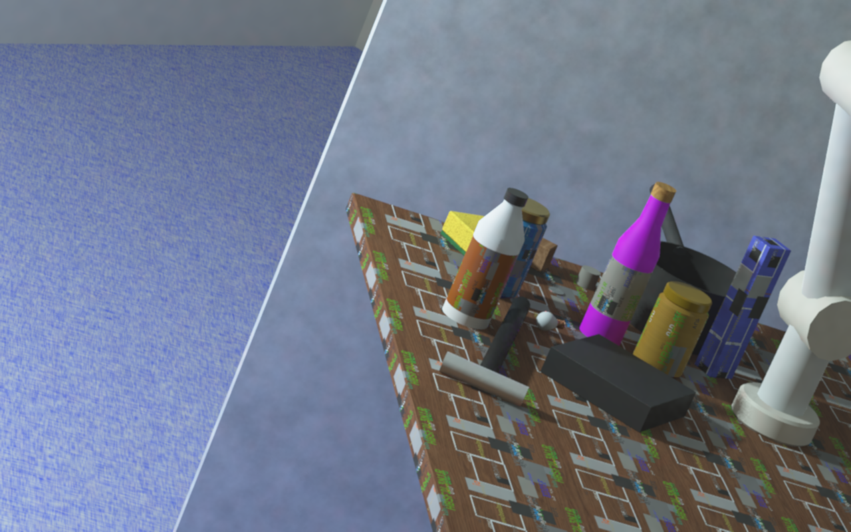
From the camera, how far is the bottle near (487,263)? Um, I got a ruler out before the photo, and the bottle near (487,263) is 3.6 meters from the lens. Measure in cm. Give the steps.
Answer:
Depth: about 360.0 cm, as given
So the depth is 360.0 cm.
